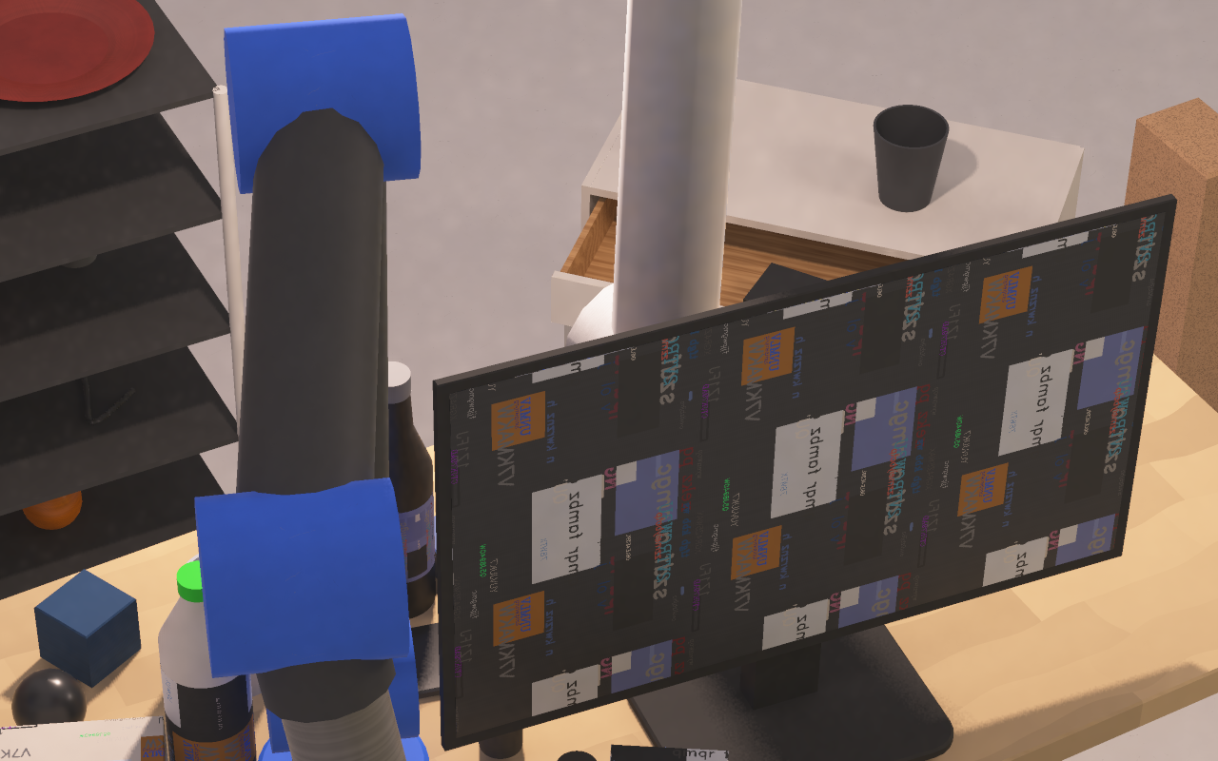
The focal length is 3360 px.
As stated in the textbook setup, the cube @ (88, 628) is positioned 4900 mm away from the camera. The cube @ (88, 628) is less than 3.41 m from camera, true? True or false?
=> false
